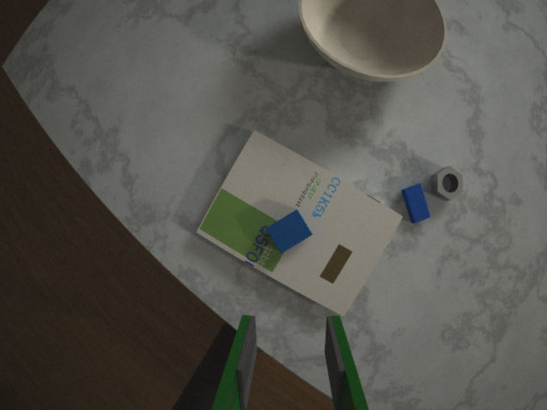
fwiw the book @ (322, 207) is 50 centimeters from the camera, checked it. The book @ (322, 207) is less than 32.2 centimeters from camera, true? No
